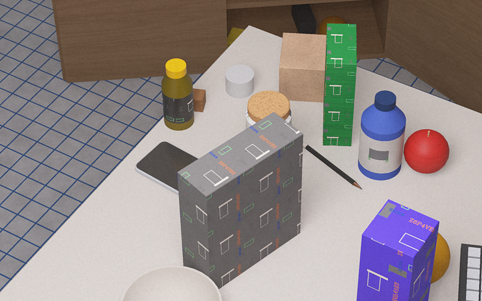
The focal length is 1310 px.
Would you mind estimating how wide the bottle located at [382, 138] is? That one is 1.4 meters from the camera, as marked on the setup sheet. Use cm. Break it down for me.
Distance from the camera ≈ 140.0 cm (as stated)
Edge pixels: (360, 133), (404, 137)
Apparent span = sqrt((404 - 360)^2 + (137 - 133)^2) = 44 px
Real span = distance from the camera * apparent span / focal length = 140.0 * 44 / 1310 = 4.7 cm
